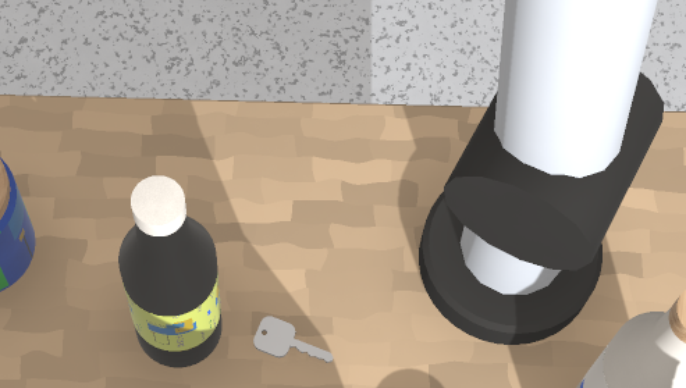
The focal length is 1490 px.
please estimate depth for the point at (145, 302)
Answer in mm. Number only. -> 899
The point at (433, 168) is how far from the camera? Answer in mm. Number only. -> 1089
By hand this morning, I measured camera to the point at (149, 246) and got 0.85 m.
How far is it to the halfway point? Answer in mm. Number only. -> 425
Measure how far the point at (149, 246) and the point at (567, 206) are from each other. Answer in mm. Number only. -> 237
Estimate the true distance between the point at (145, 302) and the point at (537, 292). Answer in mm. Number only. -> 280
